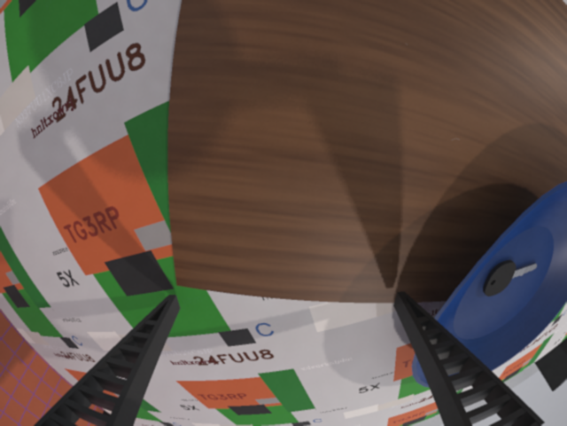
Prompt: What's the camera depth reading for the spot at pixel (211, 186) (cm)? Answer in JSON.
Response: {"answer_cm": 9.8}

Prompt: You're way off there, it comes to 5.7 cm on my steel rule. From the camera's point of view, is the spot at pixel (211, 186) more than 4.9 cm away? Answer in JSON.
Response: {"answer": true}

